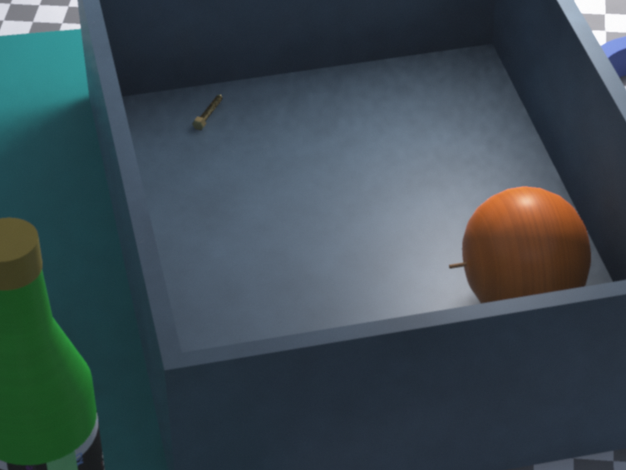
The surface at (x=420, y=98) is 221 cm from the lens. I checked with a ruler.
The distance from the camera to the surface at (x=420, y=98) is 221 cm.
